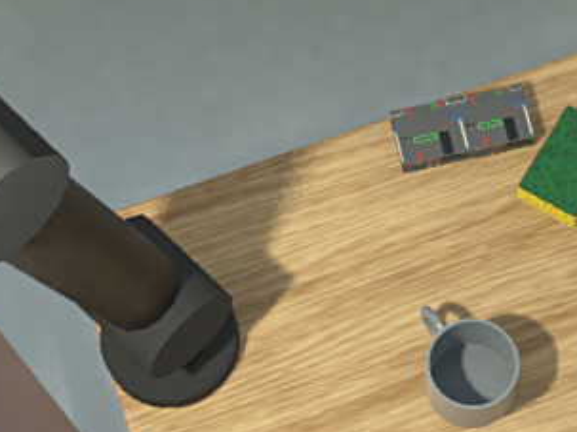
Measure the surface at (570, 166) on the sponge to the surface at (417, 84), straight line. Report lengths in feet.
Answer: 3.5 feet
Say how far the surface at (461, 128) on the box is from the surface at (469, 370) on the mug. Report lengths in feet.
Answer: 0.8 feet
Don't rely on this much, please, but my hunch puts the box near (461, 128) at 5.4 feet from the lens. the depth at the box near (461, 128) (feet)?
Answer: 5.8 feet
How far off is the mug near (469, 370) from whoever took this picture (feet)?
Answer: 5.6 feet
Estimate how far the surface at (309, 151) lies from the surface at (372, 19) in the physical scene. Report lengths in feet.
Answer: 3.5 feet
